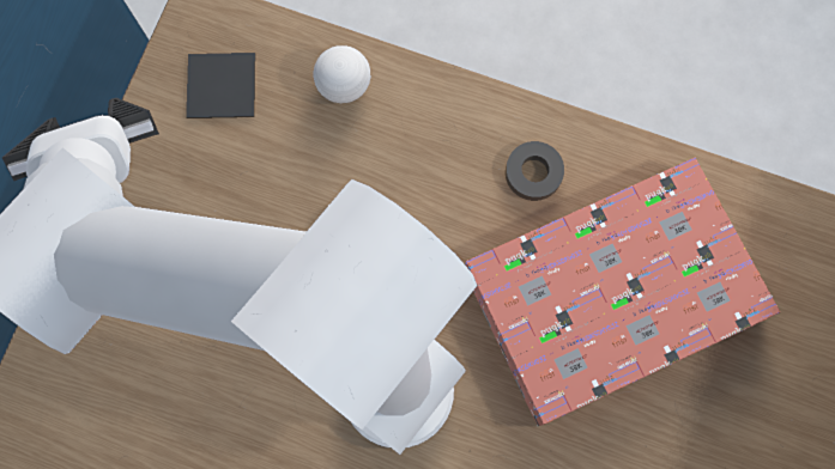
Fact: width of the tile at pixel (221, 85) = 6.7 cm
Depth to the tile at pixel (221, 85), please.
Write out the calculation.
True span = 6.7 cm (given)
Edges: (187, 85), (254, 85)
Apparent span = 254 − 187 = 67 px
Focal length ≈ 1050 px
Distance from the camera = focal length × true span ÷ apparent span = 1050 × 6.7 ÷ 67 = 105.0 cm
